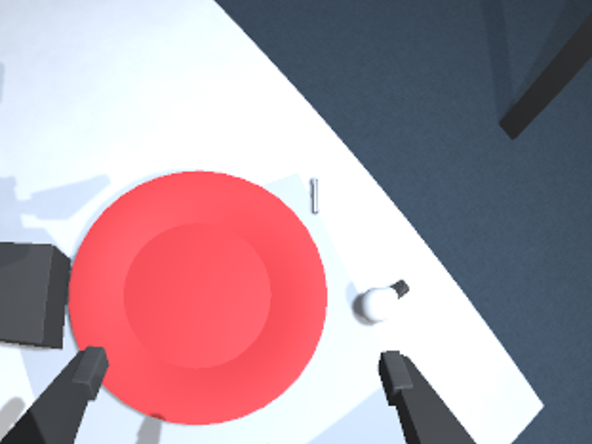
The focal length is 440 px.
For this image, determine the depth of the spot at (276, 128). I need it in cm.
53.4 cm
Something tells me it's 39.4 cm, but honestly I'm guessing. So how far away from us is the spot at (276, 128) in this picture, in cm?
53.4 cm
